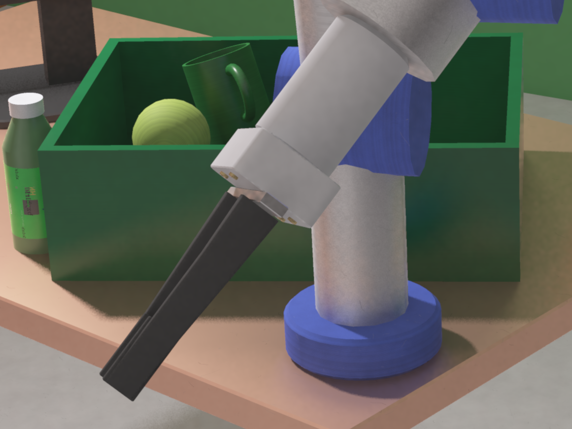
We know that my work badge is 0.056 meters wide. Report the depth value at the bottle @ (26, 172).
1.73 meters
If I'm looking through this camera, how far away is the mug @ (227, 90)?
1.8 meters
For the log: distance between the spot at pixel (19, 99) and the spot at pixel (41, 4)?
0.41 meters
